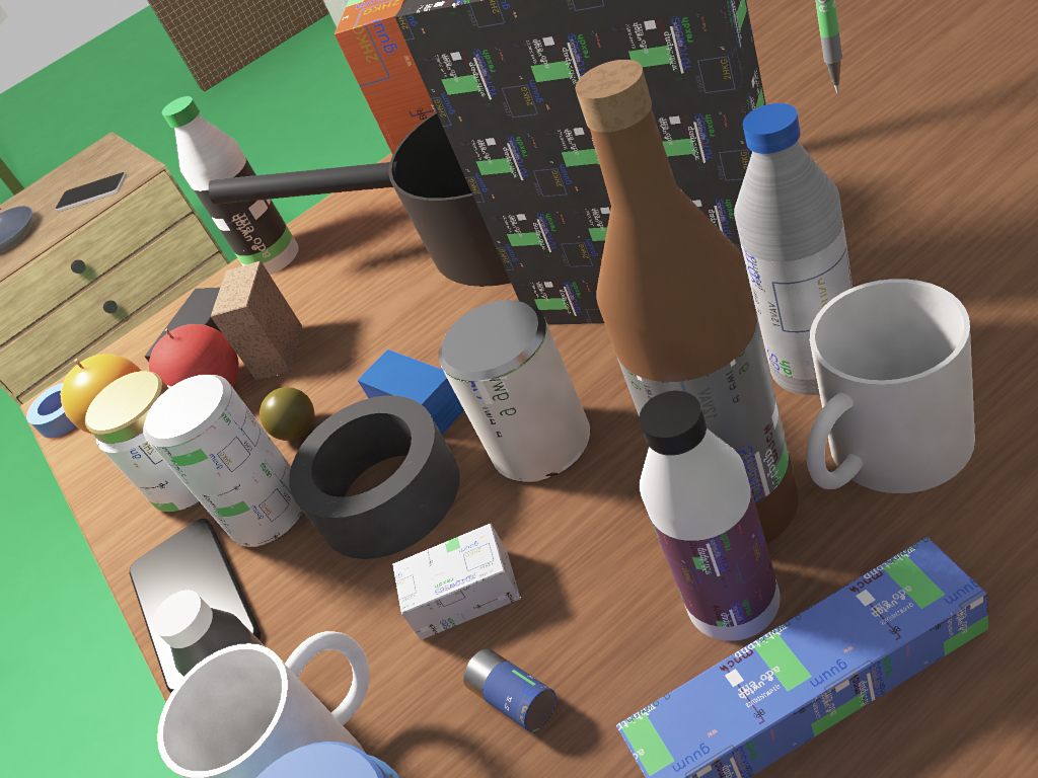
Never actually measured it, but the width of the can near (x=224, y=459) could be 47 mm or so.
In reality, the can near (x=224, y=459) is 63 mm wide.
